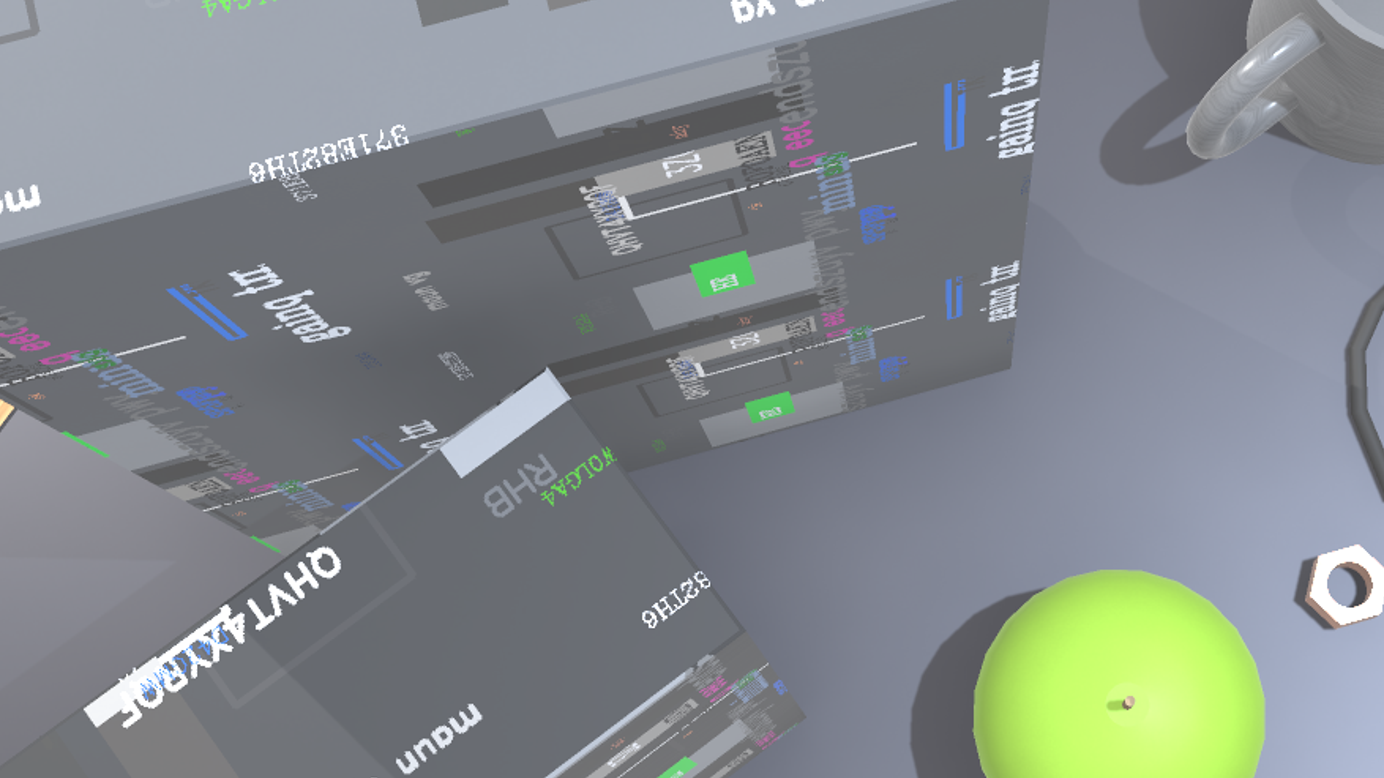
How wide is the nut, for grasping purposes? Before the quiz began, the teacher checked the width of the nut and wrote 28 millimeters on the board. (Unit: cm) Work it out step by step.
Physical size ≈ 2.8 cm (your figure)
Answer: 2.8 cm
